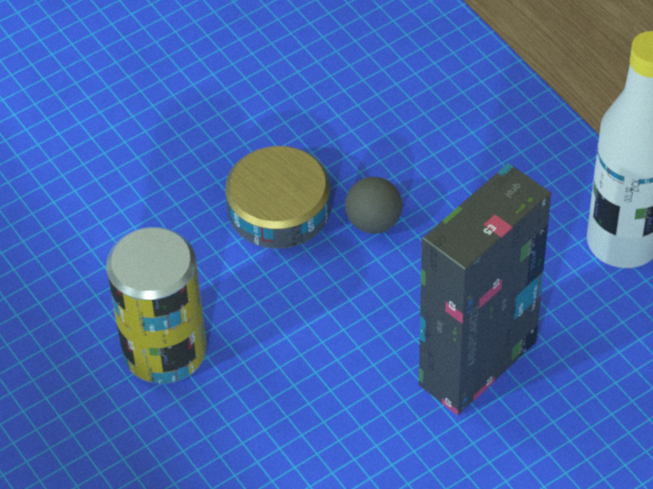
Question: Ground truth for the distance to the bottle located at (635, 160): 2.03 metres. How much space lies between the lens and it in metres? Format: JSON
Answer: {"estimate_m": 2.03}

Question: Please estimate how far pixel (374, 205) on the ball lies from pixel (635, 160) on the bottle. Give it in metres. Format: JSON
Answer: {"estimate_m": 0.28}

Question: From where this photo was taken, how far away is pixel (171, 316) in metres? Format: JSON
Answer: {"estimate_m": 2.01}

